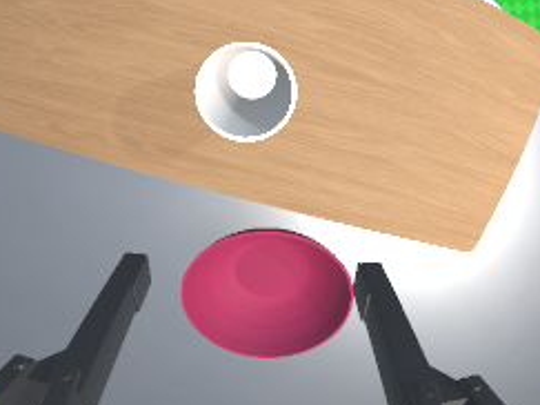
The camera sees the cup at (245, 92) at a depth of 32.6 centimeters.
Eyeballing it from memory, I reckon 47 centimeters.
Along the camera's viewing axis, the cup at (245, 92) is 32.6 centimeters out.
